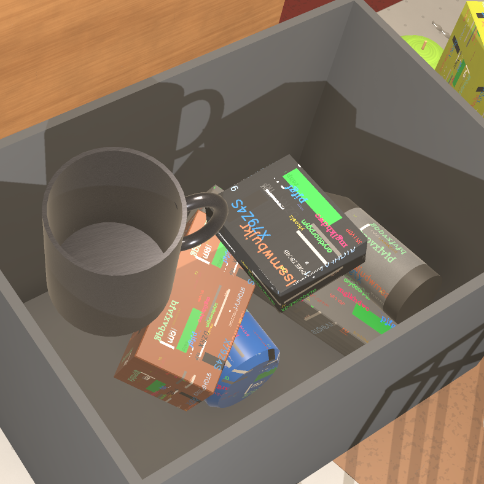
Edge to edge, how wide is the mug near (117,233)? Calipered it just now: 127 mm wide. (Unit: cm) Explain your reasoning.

True span ≈ 12.7 cm (from the question)
No estimate is needed, so the answer is 12.7 cm.
